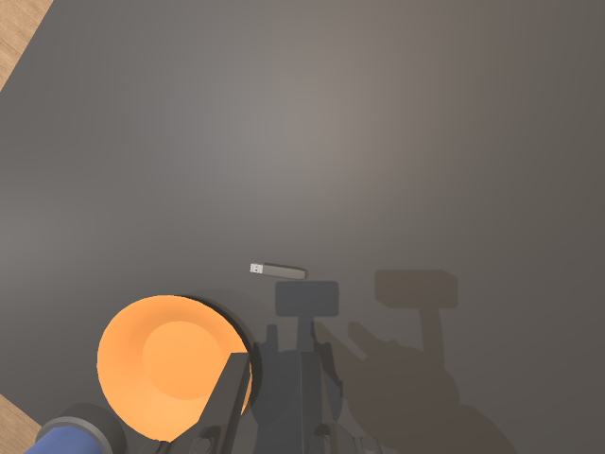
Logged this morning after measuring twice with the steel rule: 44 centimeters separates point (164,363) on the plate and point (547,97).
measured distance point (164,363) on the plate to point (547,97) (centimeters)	44
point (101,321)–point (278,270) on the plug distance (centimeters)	20.2
